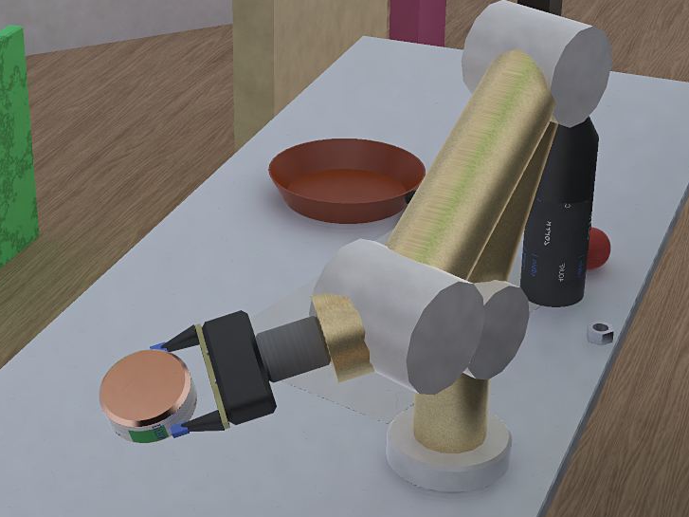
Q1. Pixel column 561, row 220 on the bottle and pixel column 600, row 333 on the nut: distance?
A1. 0.16 metres.

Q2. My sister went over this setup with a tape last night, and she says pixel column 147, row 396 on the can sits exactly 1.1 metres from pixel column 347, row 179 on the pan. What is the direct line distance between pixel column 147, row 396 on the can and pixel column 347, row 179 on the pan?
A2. 1.1 metres.

